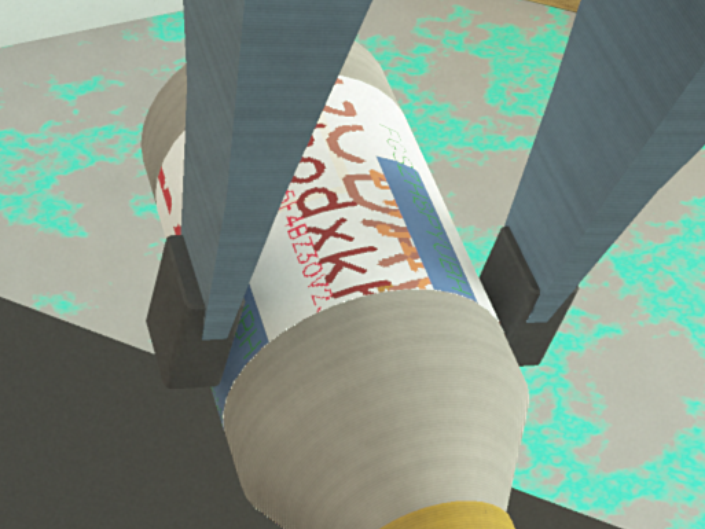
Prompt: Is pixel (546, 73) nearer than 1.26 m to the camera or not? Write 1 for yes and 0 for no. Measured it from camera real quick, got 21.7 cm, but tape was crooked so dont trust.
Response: 0

